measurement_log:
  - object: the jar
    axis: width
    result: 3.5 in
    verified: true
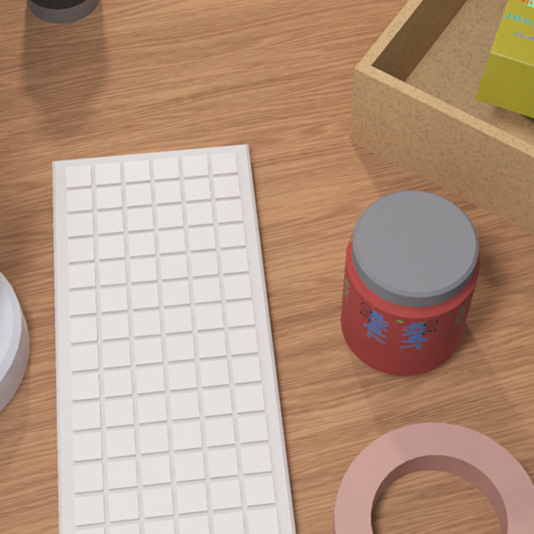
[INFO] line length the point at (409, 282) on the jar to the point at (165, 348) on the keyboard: 7.9 in
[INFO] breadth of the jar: 3.5 in
